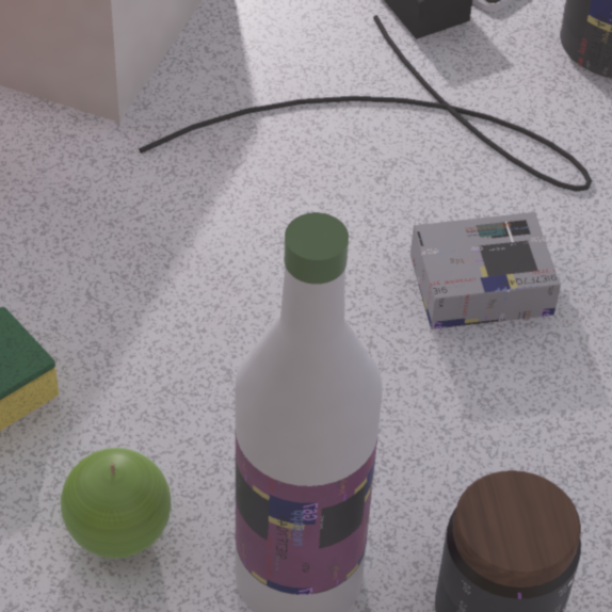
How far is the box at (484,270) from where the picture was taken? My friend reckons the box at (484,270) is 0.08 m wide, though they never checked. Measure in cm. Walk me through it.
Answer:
True span: about 9.0 cm
Edges: (416, 278), (552, 262)
Span in the image = sqrt((552 - 416)^2 + (278 - 262)^2) = 137 px
Focal length: about 1760 px
Distance = focal length * true span / span in the image = 1760 * 9.0 / 137 = 115.6 cm
